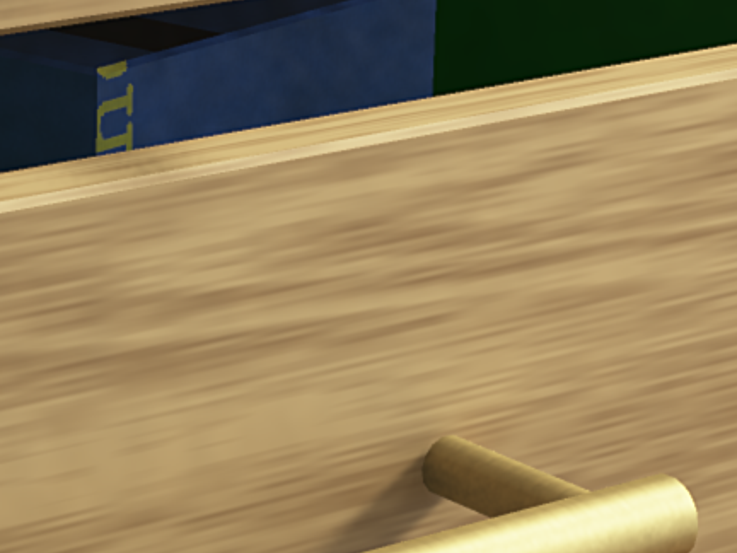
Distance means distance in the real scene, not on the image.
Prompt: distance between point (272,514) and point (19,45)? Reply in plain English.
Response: The 3D distance between point (272,514) and point (19,45) comes to 0.08 metres.

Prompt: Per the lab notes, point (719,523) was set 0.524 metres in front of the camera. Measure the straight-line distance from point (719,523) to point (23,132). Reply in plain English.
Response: Taking depth into account, point (719,523) and point (23,132) are 0.109 metres apart.

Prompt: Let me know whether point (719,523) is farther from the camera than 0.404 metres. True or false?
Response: true

